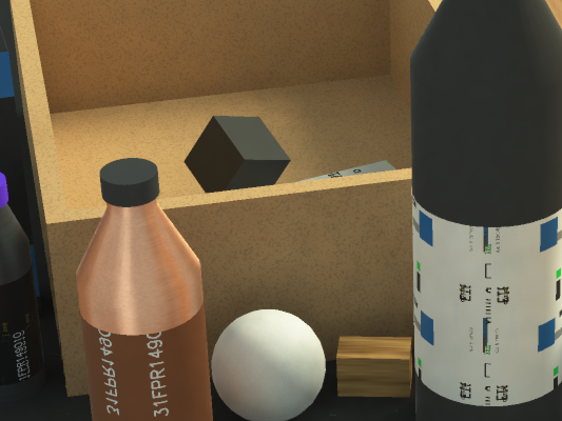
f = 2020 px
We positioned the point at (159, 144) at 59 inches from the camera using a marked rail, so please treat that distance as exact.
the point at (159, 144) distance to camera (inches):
59
